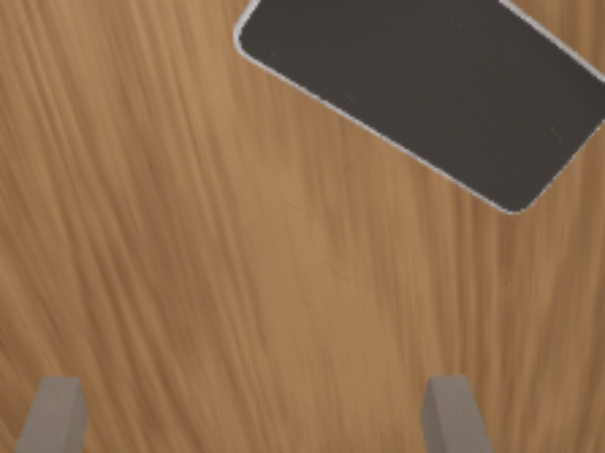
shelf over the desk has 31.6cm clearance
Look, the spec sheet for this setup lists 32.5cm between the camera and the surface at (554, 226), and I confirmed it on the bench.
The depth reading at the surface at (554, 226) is 32.5cm.
